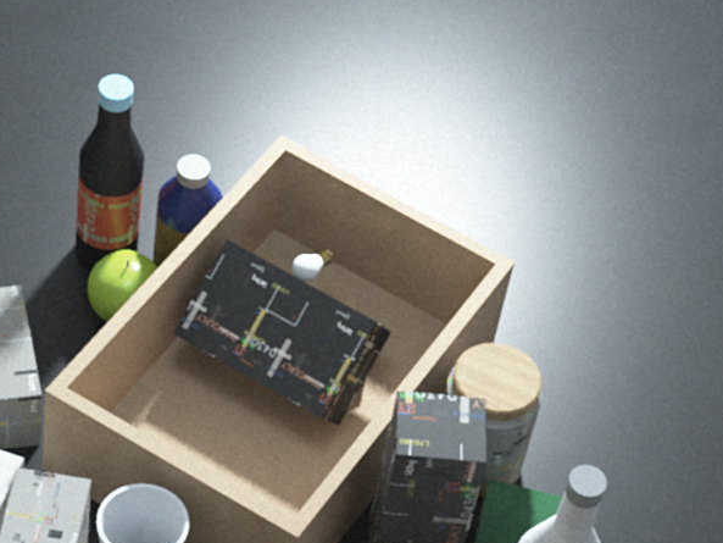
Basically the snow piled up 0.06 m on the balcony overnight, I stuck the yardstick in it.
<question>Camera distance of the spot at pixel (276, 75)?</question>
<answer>2.6 m</answer>
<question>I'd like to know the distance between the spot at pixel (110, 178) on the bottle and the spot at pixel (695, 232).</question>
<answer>0.62 m</answer>
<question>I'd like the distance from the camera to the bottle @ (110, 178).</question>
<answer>2.29 m</answer>
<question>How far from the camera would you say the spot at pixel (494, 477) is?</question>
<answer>2.26 m</answer>
